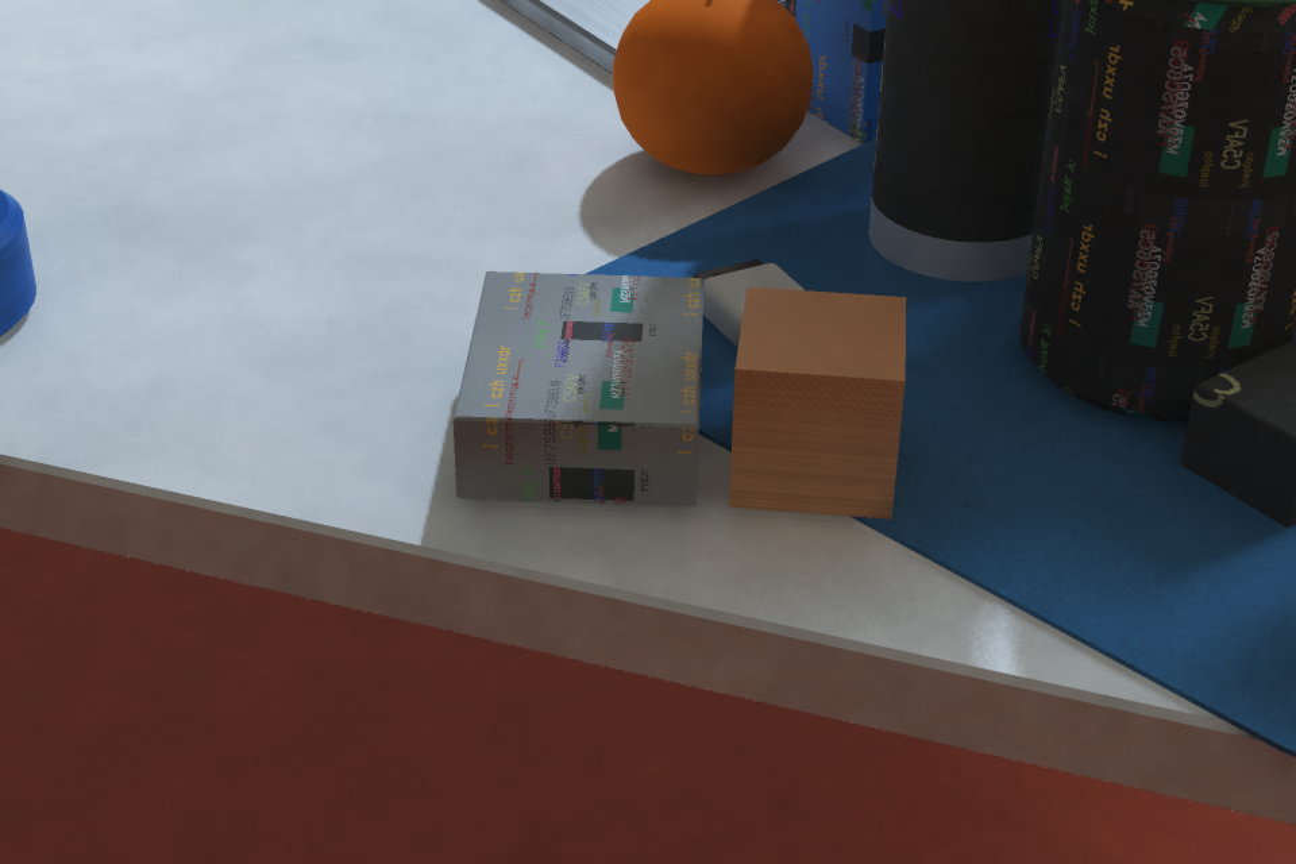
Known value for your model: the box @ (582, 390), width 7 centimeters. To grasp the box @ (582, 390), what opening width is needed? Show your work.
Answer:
True size = 7.0 cm (from the question)
There's nothing to calculate: the width is 7.0 cm.
